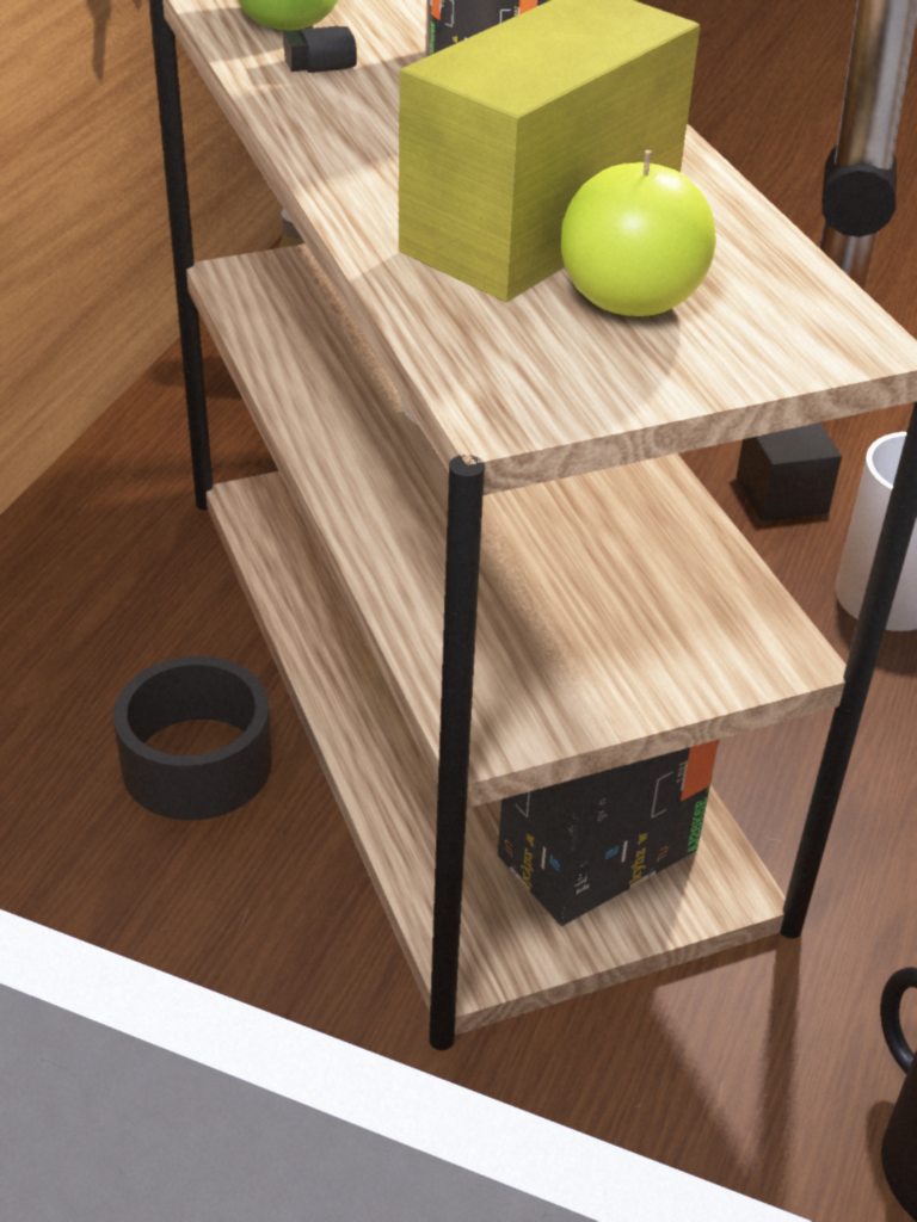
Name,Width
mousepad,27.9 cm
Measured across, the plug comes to 2.4 cm.
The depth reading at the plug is 87 cm.
